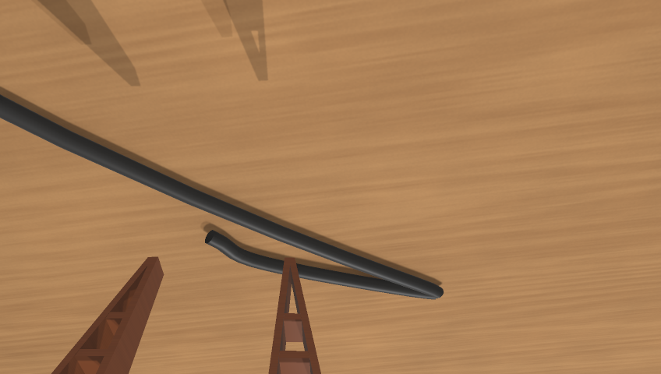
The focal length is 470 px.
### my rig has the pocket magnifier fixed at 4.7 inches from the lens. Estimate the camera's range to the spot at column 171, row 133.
roughly 5.7 inches

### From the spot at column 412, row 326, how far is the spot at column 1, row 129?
roughly 7.8 inches

